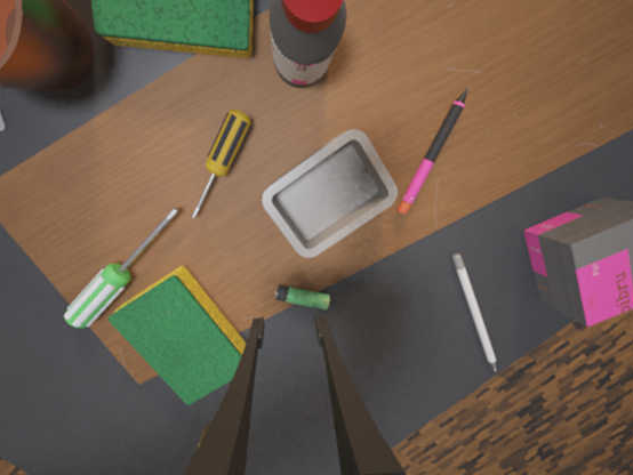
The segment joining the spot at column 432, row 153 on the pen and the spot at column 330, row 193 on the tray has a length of 9.1 cm.
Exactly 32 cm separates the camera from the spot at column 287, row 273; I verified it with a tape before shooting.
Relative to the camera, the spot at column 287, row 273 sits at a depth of 32 cm.
